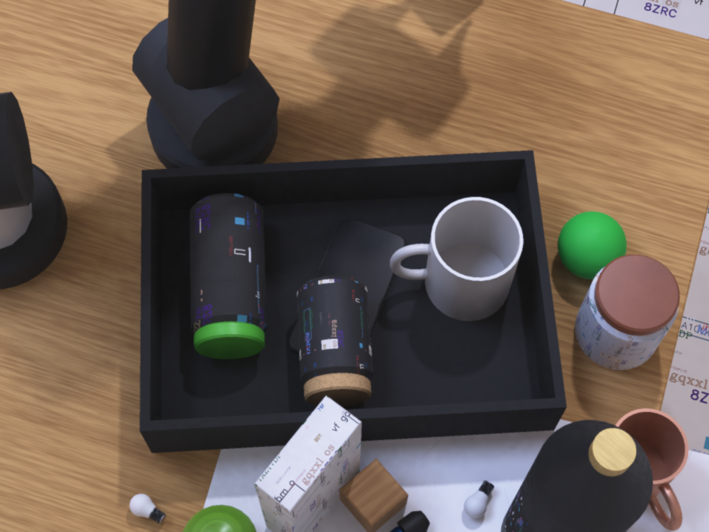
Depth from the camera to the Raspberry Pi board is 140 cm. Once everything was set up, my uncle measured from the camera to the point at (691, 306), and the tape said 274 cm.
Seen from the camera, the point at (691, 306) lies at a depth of 274 cm.
